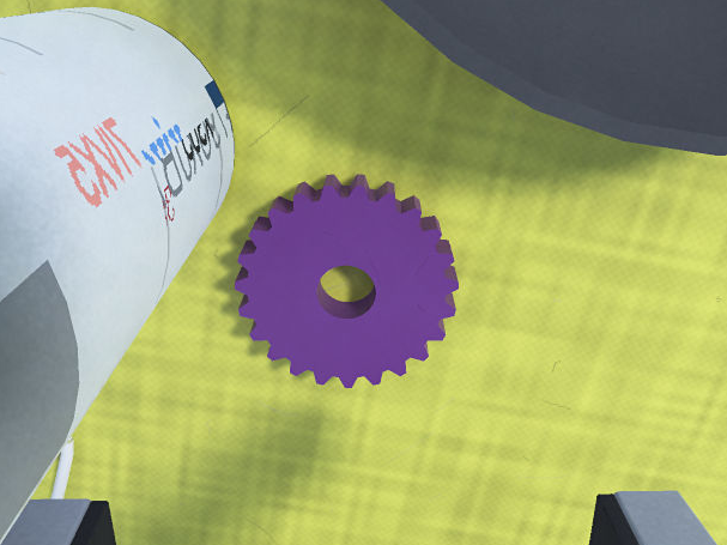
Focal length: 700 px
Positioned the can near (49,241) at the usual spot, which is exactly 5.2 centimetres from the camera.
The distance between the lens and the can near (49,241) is 5.2 centimetres.
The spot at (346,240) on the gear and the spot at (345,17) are 3.5 centimetres apart.
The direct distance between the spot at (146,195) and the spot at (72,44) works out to 2.1 centimetres.
